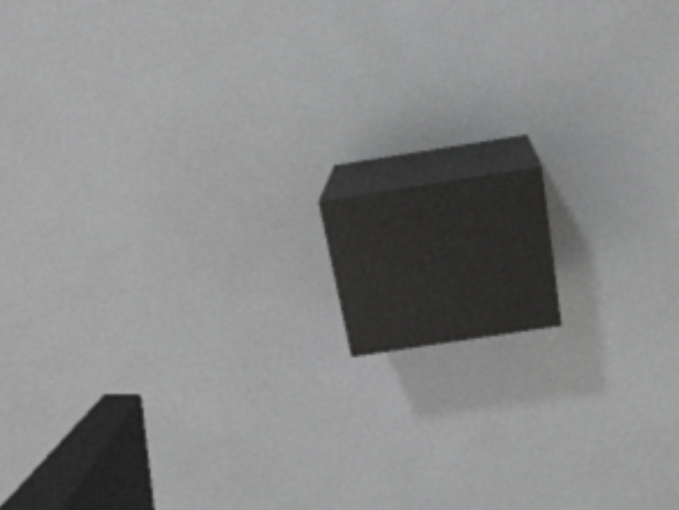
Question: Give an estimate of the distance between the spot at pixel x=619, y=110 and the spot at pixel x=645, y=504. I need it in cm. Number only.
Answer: 11.7

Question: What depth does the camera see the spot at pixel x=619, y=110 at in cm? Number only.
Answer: 23.4

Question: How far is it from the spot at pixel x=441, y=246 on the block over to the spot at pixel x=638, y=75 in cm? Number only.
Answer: 6.9

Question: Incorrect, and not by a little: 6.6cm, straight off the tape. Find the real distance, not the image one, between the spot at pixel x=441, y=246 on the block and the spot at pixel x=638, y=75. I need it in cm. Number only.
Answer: 6.6

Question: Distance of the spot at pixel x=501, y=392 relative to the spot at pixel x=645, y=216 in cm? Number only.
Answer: 6

